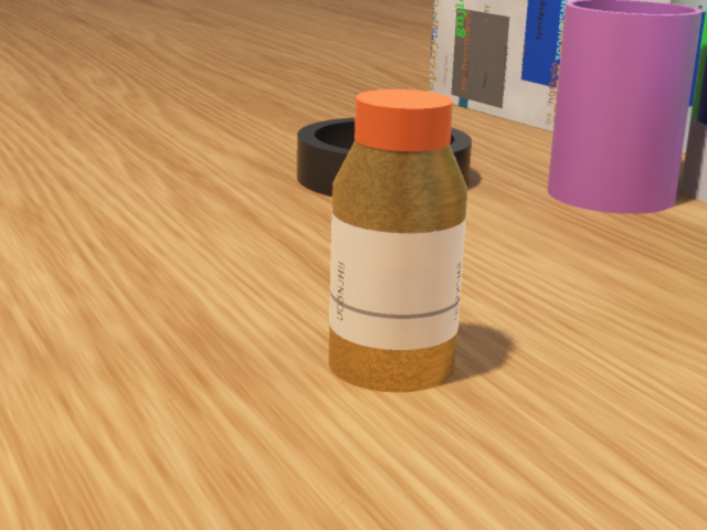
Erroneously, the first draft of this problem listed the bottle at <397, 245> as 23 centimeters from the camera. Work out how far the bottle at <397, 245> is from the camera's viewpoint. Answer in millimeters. 321 millimeters
